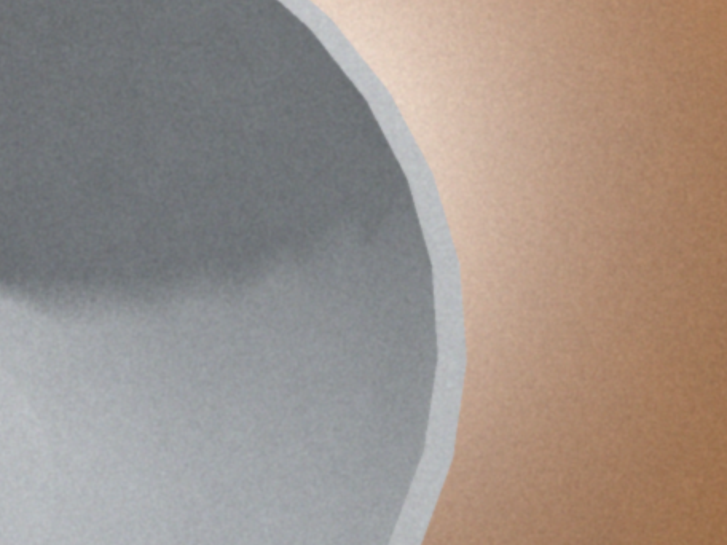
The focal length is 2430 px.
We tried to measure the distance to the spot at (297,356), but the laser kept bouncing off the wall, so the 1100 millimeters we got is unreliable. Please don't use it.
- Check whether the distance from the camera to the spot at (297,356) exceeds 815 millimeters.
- no
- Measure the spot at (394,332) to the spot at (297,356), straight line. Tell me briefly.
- Around 18 millimeters, point to point.
